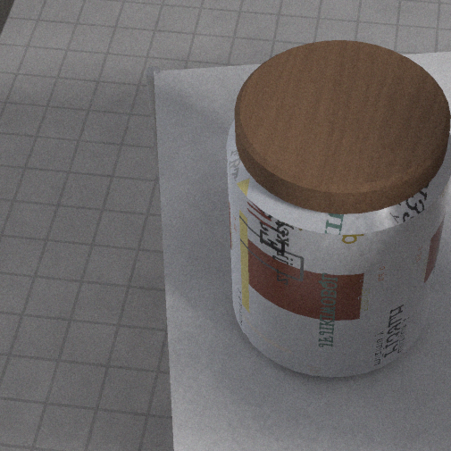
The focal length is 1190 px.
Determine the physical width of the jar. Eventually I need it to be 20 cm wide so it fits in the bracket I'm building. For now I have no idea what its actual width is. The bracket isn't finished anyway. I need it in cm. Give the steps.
Depth ≈ 44.6 cm
Edges: (229, 208), (446, 208)
Span in the image = 446 - 229 = 217 px
True span = depth × span in the image / focal length = 44.6 × 217 / 1190 = 8.1 cm
